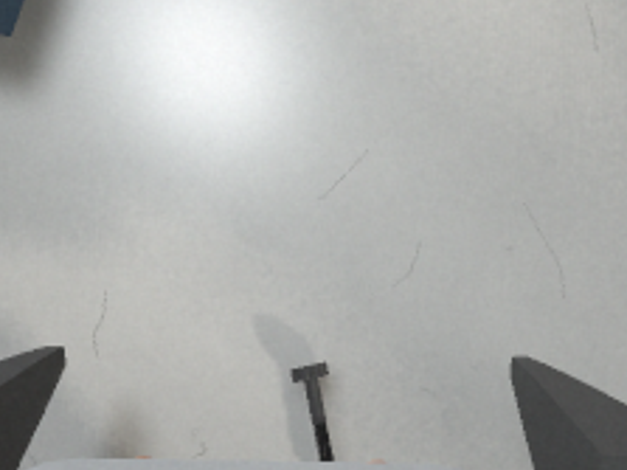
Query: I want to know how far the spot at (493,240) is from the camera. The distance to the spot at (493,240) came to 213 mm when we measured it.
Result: 213 mm
